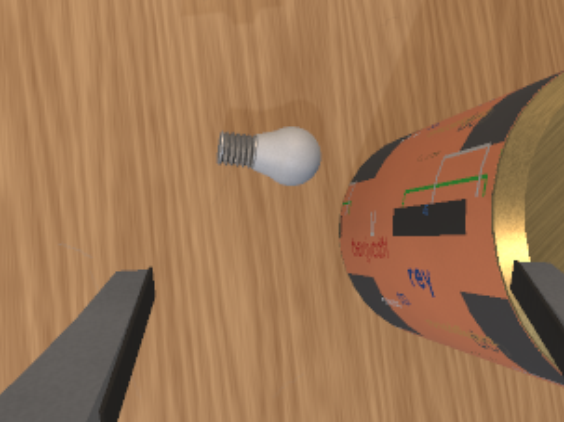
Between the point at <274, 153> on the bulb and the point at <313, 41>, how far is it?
~5.3 cm
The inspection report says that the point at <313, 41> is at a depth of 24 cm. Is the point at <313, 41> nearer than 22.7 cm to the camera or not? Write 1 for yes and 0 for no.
0
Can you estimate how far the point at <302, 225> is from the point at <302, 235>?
0.4 cm
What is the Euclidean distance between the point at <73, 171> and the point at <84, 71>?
Straight line: 3.7 cm.
